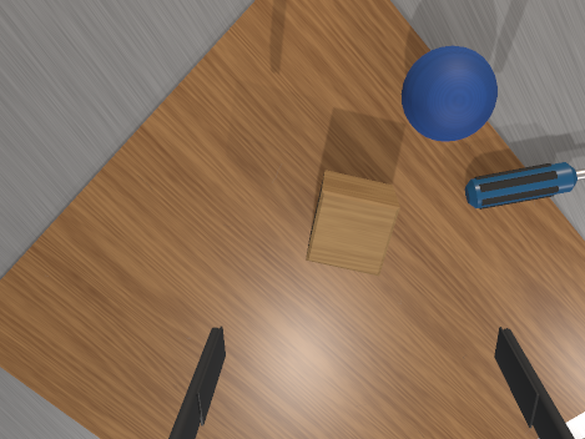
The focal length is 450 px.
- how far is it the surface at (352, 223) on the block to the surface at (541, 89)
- 4.4 inches
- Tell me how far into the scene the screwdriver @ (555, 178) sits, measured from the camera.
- 8 inches
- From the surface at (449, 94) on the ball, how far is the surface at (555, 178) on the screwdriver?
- 3 inches
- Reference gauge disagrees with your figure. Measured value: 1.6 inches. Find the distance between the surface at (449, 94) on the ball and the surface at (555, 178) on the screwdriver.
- 1.6 inches
